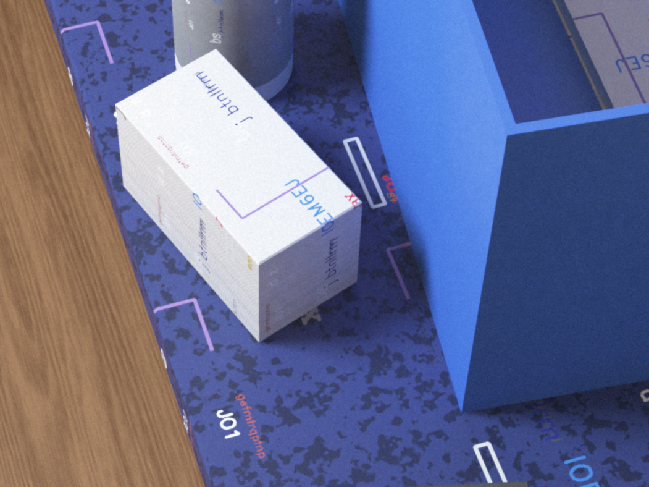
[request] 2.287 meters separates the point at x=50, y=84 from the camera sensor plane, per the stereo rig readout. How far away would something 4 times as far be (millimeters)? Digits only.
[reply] 9148
